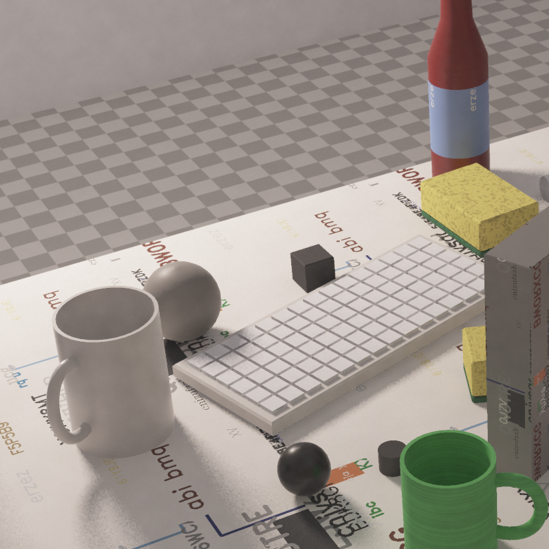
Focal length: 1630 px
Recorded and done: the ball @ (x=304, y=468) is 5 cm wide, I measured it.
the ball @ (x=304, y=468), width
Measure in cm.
5 cm

